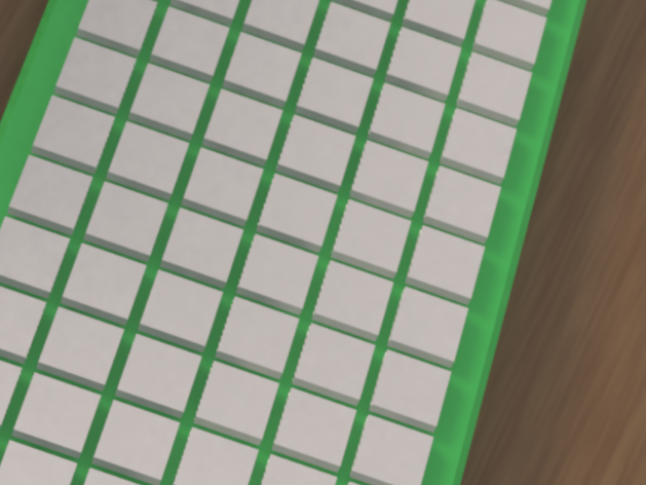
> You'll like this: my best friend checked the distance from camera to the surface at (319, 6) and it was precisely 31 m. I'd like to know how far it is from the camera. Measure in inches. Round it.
I think there's been a mix-up: it looks like 31 inches, not 31 m.
